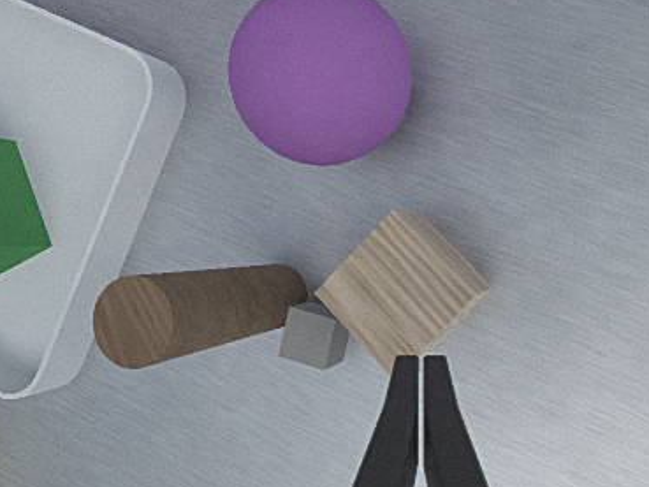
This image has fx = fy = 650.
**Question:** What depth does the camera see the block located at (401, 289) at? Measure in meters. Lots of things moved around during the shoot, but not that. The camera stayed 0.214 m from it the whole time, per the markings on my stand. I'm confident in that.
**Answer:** 0.214 m.

